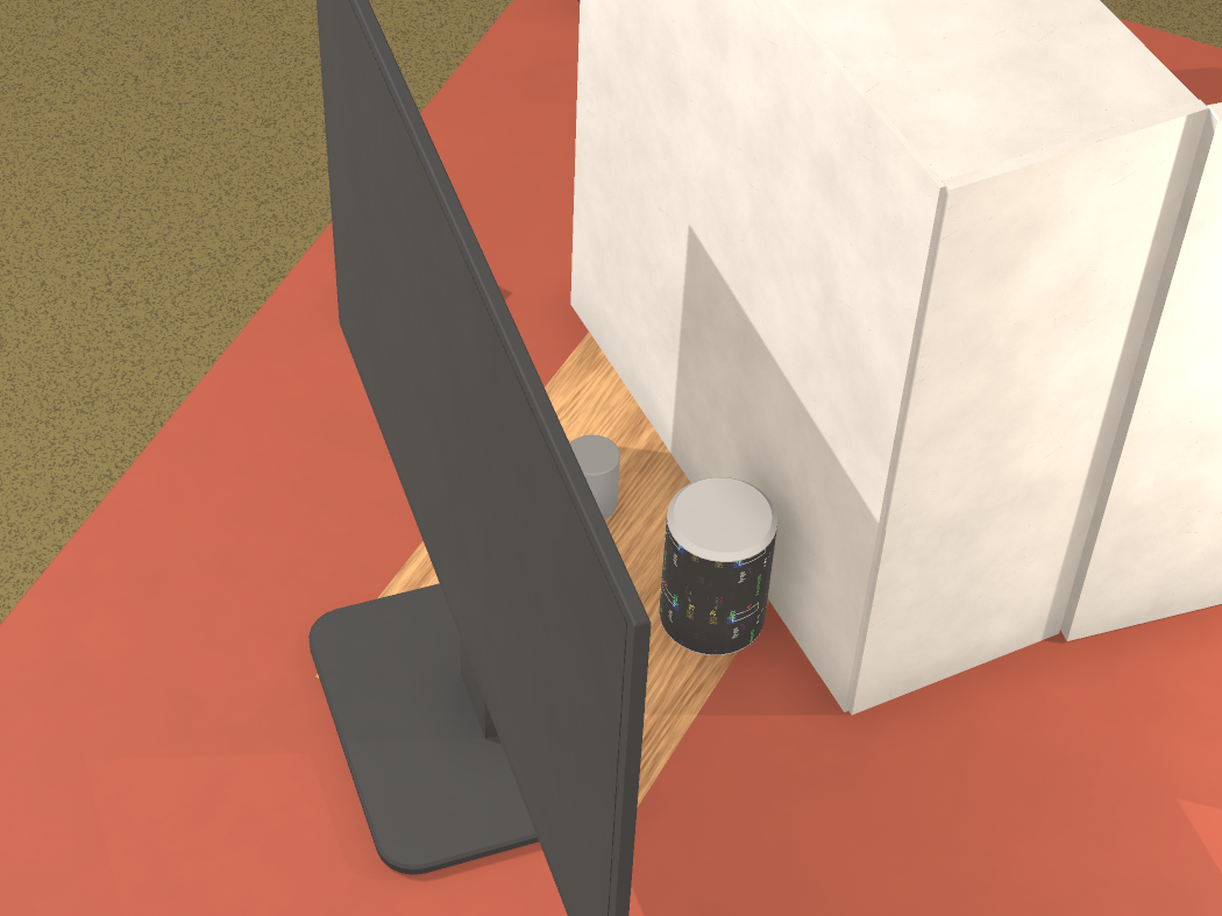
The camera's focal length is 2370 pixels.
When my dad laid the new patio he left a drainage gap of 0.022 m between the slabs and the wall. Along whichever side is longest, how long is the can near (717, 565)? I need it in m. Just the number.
0.13
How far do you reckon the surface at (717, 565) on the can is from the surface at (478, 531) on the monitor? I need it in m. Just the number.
0.24
